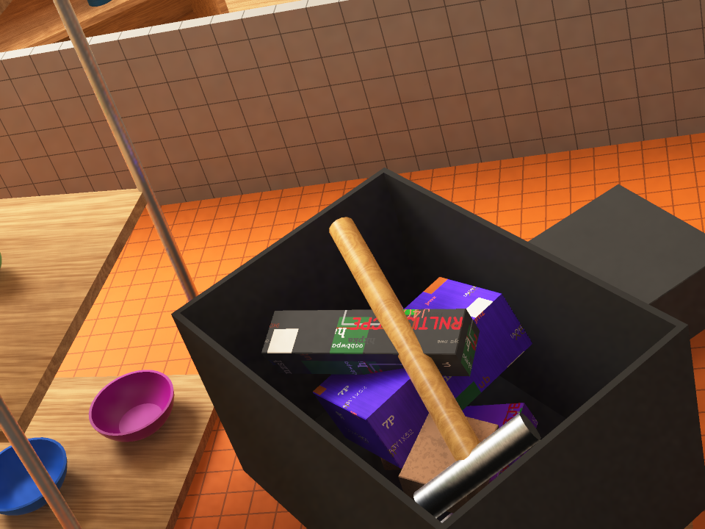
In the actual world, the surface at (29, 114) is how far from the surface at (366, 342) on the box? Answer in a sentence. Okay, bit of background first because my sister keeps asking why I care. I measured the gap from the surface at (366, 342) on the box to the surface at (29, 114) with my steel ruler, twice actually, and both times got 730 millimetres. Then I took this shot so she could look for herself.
The direct distance between the surface at (366, 342) on the box and the surface at (29, 114) works out to 730 millimetres.
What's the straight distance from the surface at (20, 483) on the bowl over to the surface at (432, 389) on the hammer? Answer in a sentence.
From the surface at (20, 483) on the bowl to the surface at (432, 389) on the hammer it is 520 millimetres.
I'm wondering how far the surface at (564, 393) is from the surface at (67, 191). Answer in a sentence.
Taking depth into account, the surface at (67, 191) and the surface at (564, 393) are 810 millimetres apart.
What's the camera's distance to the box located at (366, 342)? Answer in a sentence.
The range from the camera to the box located at (366, 342) is 1096 millimetres.
